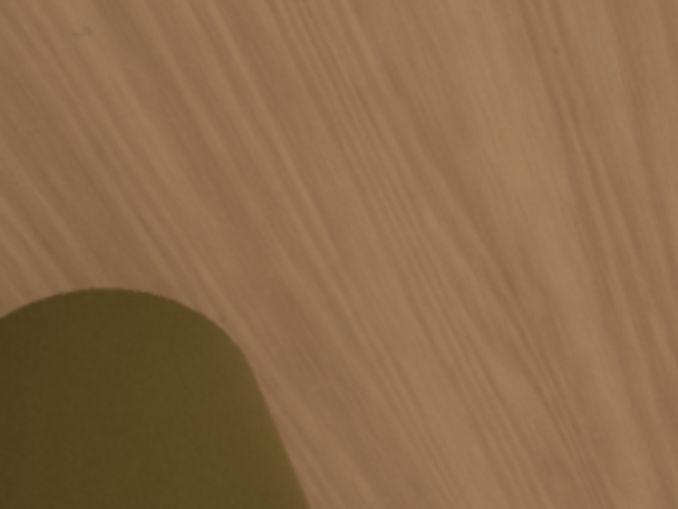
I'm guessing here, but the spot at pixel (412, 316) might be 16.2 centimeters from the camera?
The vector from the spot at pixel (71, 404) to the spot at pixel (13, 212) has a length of 4.9 centimeters.
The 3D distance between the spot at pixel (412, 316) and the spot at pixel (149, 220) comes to 6.9 centimeters.
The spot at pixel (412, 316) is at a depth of 24.7 centimeters.
